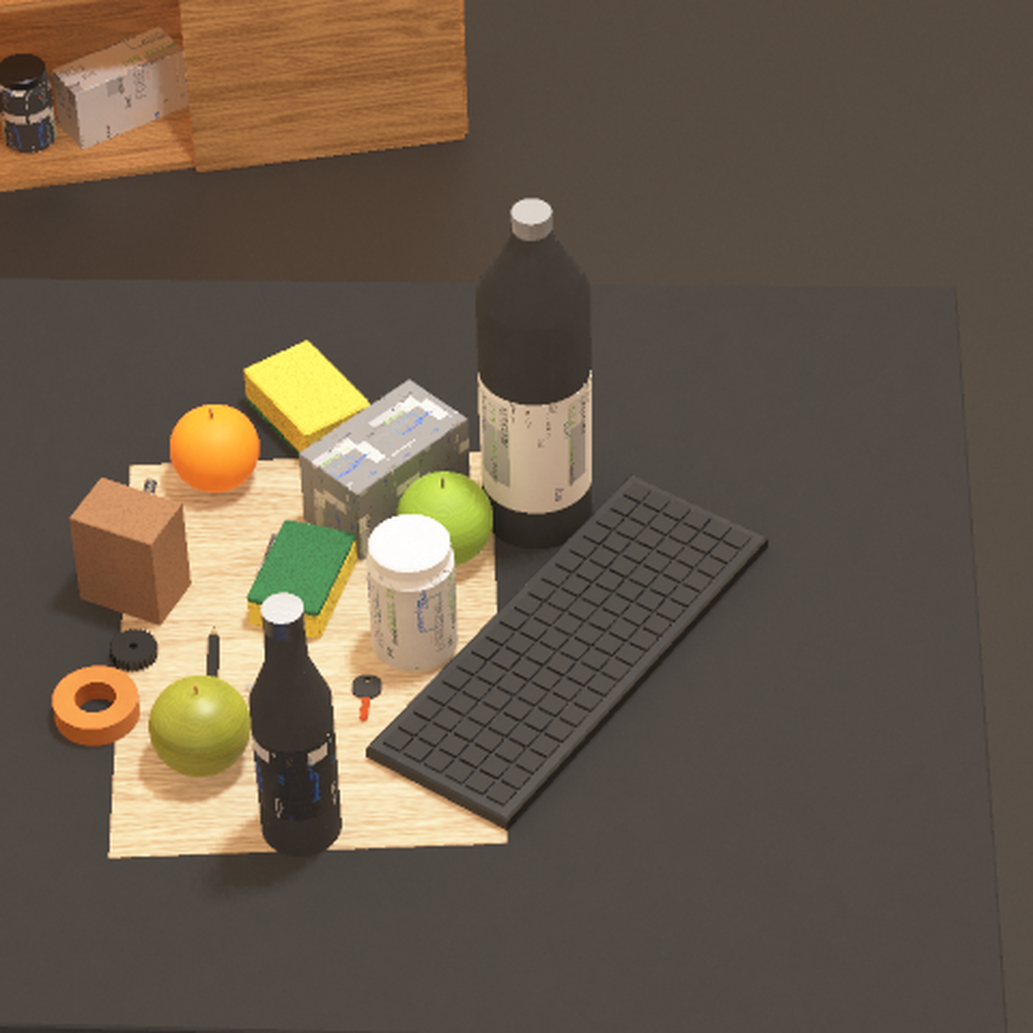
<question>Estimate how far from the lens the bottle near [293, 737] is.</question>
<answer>About 268 centimeters</answer>
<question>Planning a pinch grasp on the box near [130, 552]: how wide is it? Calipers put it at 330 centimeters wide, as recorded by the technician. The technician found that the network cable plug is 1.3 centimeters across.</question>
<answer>I think there's been a mix-up: it looks like 10 centimeters, not 330 centimeters.</answer>
